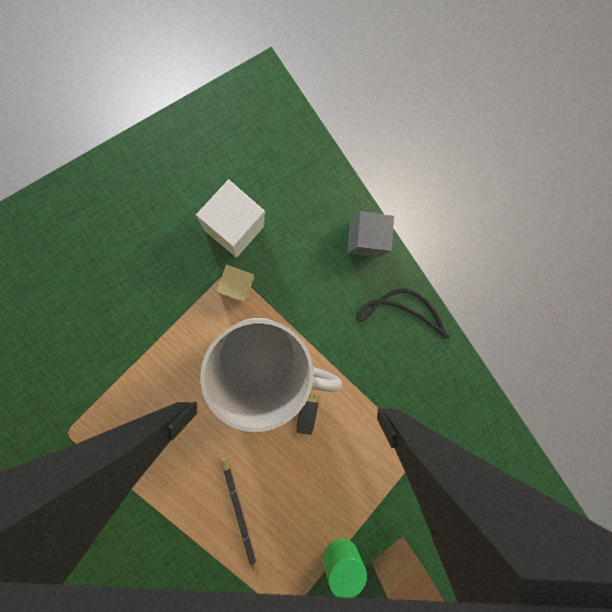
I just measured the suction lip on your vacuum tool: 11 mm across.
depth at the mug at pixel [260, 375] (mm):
340
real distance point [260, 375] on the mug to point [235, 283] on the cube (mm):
102
